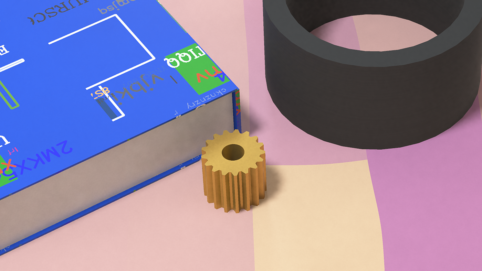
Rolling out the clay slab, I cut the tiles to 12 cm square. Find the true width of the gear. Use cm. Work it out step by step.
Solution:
Depth ≈ 69.6 cm
Opposite edges: (202, 173), (265, 169)
Span in pixels = √((265 - 202)² + (173 - 169)²) = 63 px
Focal length ≈ 1720 px
Actual span = depth · span in pixels / focal length = 69.6 · 63 / 1720 = 2.5 cm
